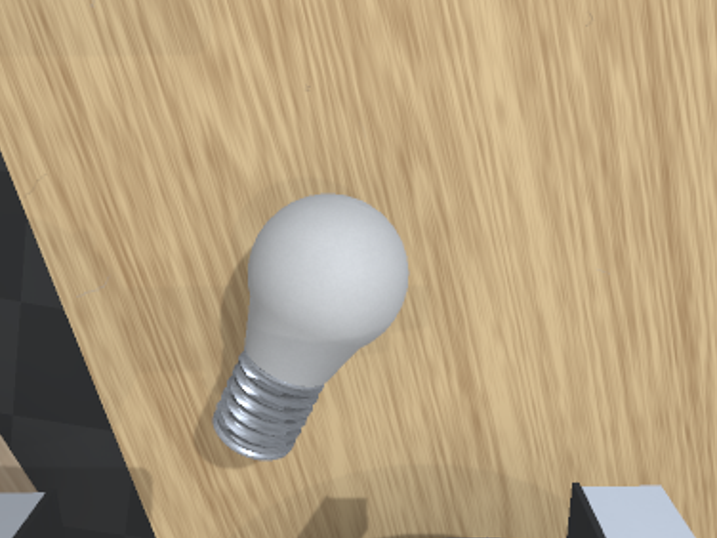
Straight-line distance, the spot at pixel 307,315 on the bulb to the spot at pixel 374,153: 57 millimetres.
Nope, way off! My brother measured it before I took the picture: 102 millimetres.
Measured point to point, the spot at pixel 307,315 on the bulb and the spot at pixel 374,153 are 102 millimetres apart.
